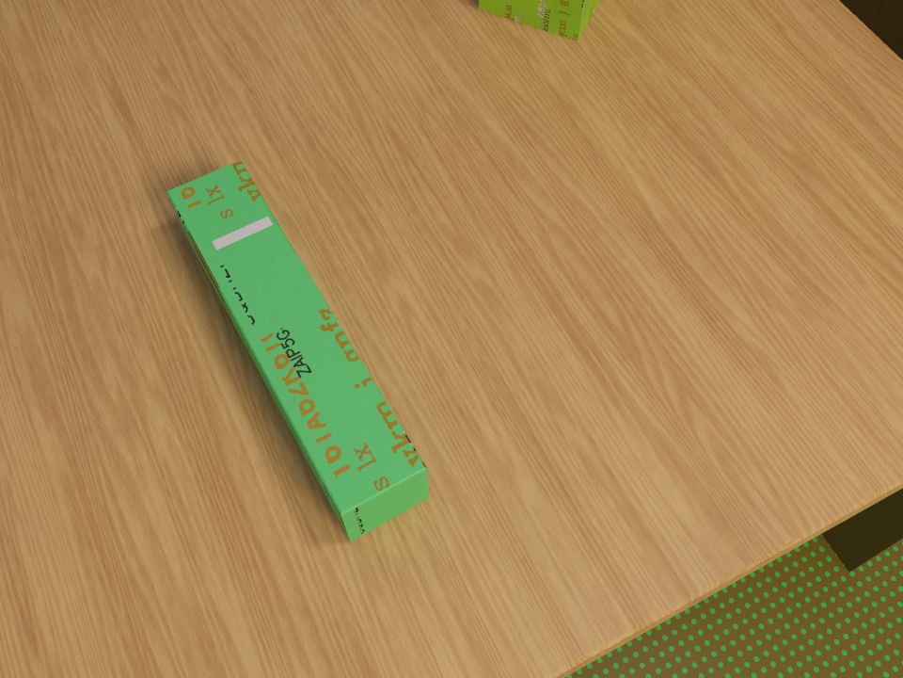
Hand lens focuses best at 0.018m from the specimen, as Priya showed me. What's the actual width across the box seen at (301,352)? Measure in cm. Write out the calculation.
Depth ≈ 39.8 cm
Edges: (256, 367), (338, 323)
Size in the image = √((338 - 256)² + (367 - 323)²) = 93 px
Focal length ≈ 870 px
Actual size = depth · size in the image / focal length = 39.8 · 93 / 870 = 4.3 cm
